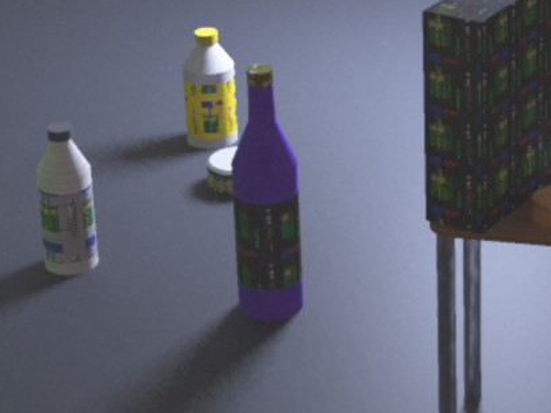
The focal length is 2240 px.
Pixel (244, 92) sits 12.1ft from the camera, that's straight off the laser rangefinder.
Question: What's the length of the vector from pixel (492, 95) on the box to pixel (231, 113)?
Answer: I get 3.6ft.

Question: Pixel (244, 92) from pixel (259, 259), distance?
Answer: I get 2.6ft.

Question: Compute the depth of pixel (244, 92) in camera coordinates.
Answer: It's 12.1ft.

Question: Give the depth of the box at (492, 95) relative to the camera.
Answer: 8ft from the camera.

